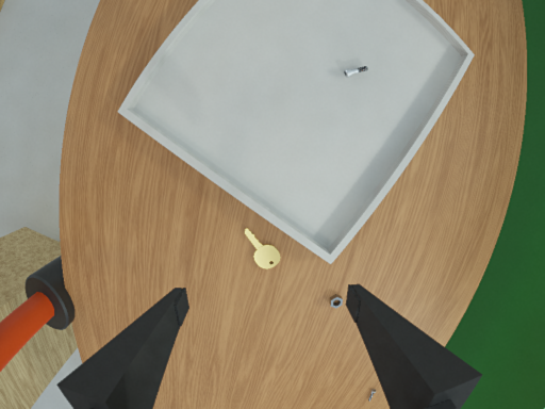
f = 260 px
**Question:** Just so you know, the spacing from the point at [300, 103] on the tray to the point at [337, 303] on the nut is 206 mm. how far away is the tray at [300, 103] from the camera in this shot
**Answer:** About 217 mm.

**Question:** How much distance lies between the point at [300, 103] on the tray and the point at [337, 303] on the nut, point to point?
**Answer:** 206 mm.

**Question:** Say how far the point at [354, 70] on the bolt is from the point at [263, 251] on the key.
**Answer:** About 189 mm.

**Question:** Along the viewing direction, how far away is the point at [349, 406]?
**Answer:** About 316 mm.

